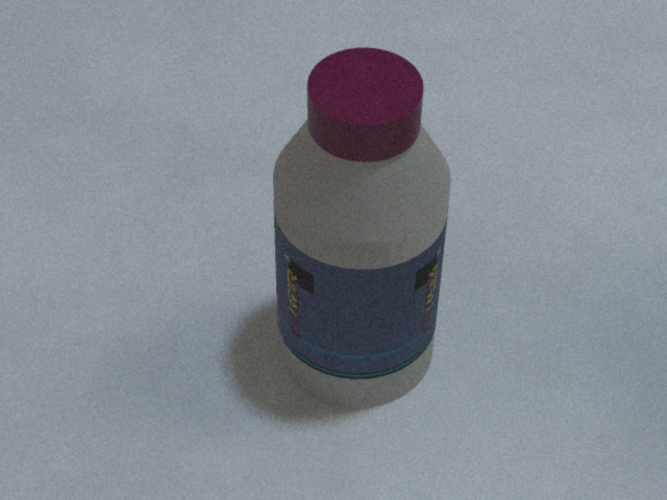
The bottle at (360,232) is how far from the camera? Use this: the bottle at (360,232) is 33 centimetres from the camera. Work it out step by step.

Distance ≈ 33.0 cm (from the question)
There's nothing to calculate: the depth is 33.0 cm.
